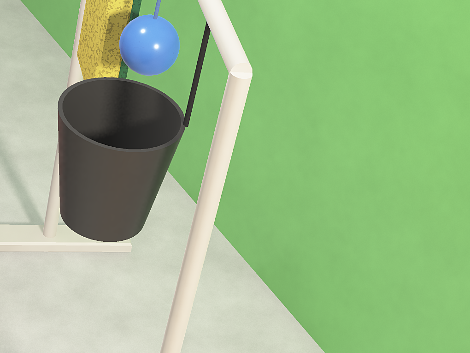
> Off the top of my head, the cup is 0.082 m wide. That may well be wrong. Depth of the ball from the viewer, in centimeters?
94
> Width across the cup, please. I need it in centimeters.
7.3
